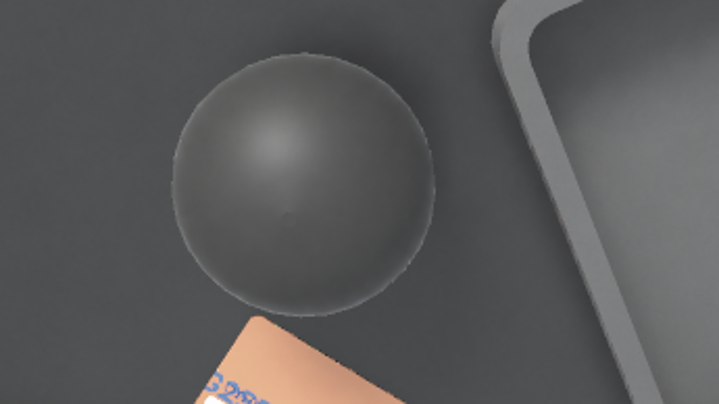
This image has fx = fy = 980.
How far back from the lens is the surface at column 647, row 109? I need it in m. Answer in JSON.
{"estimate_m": 0.273}
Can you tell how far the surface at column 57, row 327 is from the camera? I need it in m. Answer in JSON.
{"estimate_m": 0.303}
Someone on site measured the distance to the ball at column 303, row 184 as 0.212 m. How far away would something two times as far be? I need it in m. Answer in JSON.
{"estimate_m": 0.424}
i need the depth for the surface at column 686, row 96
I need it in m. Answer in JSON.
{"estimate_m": 0.262}
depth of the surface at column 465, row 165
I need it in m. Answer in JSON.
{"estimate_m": 0.273}
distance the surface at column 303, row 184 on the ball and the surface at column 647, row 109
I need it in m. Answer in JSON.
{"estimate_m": 0.106}
